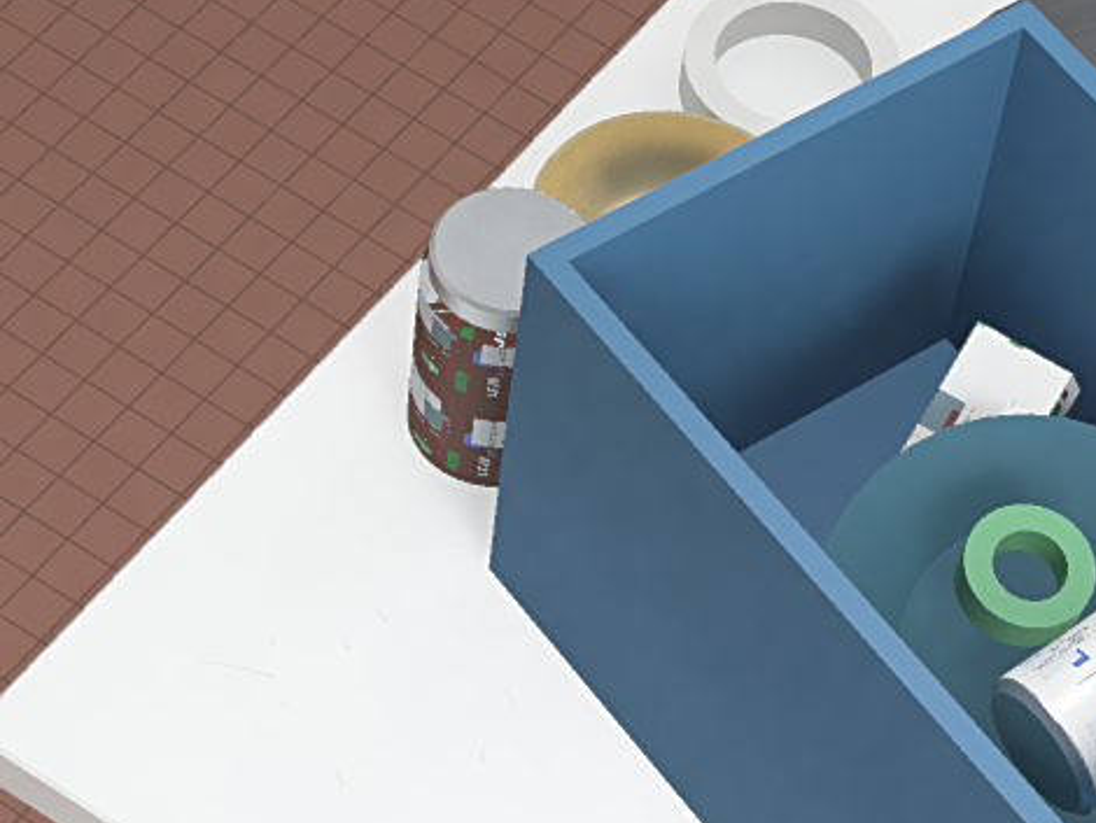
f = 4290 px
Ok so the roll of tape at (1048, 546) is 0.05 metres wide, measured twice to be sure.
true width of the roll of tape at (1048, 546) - 0.05 metres.
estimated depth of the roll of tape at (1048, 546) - 1.63 metres.
